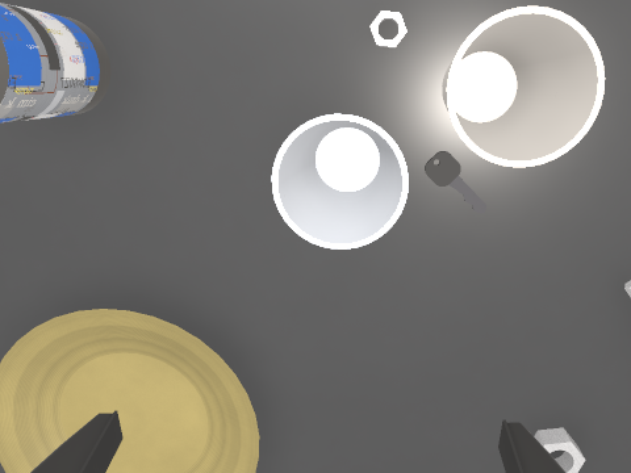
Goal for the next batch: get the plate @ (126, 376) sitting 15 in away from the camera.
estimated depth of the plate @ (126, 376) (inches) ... 16
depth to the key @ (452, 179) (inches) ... 14
